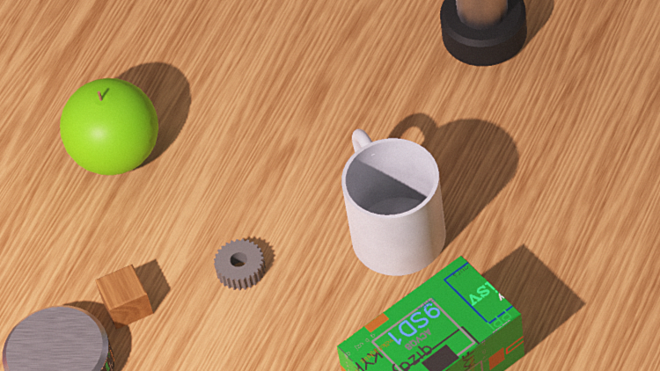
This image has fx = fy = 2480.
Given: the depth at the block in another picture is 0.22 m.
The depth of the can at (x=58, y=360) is 1.95 m.
